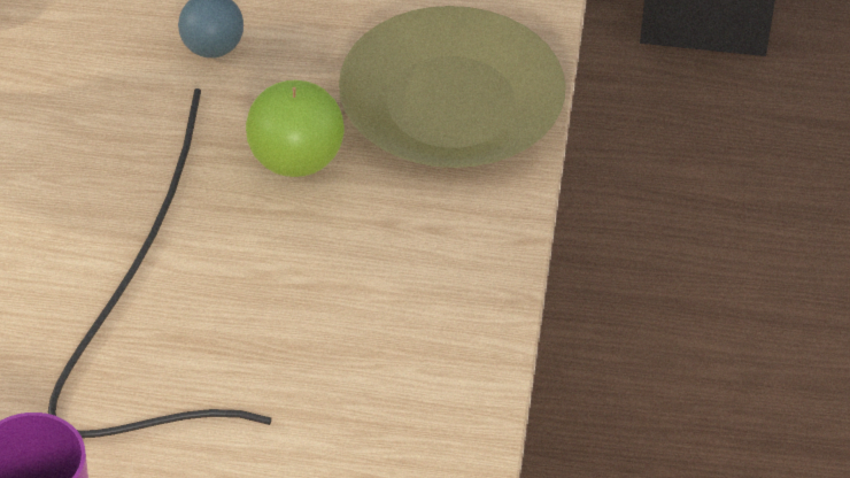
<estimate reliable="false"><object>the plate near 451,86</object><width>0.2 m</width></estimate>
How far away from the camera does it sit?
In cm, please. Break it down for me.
True span ≈ 19.1 cm
Opposite edges: (339, 86), (564, 86)
Span in the image = 564 - 339 = 225 px
Focal length ≈ 2830 px
Distance from the camera = focal length · true span / span in the image = 2830 · 19.1 / 225 = 240.2 cm
